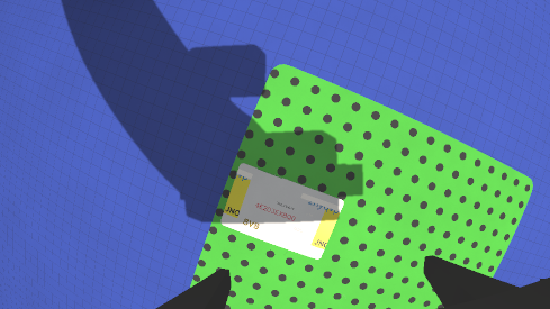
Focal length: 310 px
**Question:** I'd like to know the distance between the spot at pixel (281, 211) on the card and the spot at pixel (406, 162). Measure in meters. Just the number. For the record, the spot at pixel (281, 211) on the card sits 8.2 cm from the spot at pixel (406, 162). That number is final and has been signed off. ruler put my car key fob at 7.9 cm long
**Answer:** 0.082

